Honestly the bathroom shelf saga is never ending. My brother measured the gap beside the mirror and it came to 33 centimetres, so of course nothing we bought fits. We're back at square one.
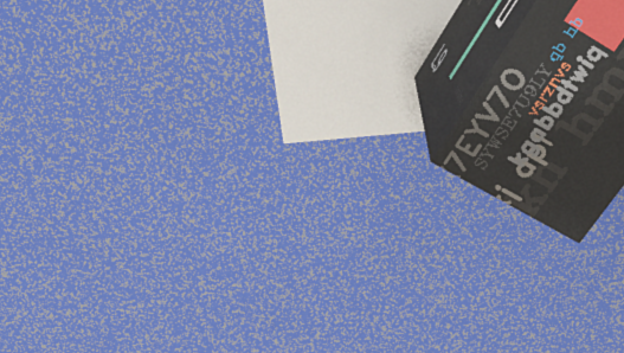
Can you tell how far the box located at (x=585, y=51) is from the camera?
The camera is 20.6 centimetres from the box located at (x=585, y=51).

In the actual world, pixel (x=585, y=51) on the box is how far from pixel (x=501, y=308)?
My estimate is 15.6 centimetres.

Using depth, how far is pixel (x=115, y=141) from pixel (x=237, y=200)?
Around 5.1 centimetres, point to point.

